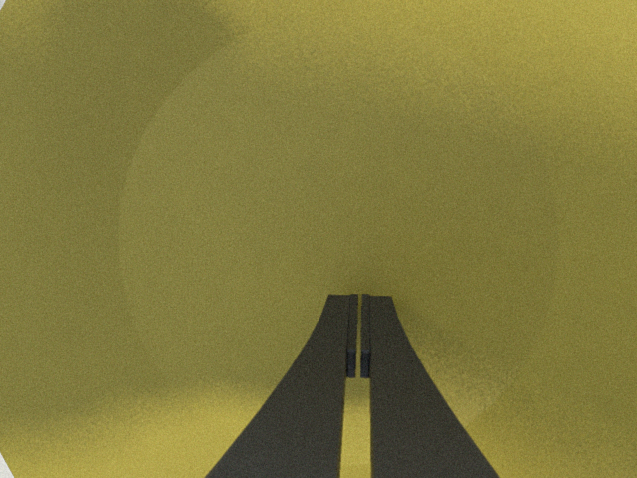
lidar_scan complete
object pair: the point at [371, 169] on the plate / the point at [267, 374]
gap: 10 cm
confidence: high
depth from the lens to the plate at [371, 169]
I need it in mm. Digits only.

201

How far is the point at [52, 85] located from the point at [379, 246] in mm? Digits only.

160

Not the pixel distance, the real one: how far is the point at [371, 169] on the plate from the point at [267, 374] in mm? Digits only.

100

